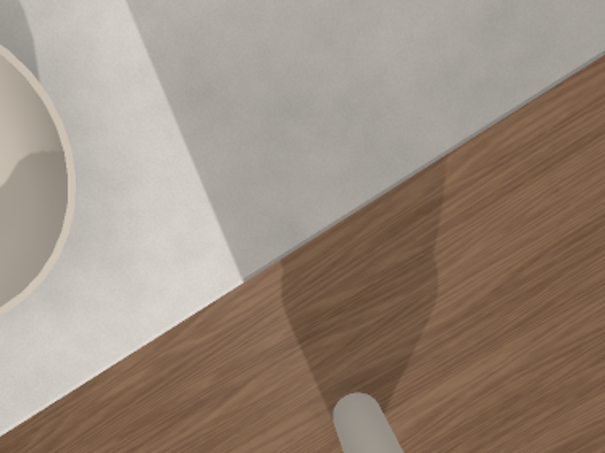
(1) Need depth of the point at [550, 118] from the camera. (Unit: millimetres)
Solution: around 1149 mm
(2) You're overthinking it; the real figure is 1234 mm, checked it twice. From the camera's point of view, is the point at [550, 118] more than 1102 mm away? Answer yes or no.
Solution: yes
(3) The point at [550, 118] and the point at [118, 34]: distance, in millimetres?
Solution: around 1091 mm
